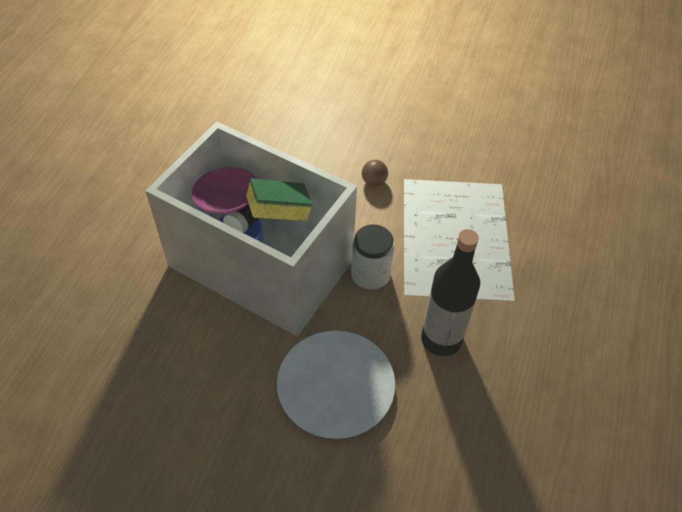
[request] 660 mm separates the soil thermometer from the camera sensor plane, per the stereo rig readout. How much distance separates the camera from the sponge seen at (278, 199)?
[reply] Approx. 1205 mm
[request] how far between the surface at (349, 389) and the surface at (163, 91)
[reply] Approx. 881 mm
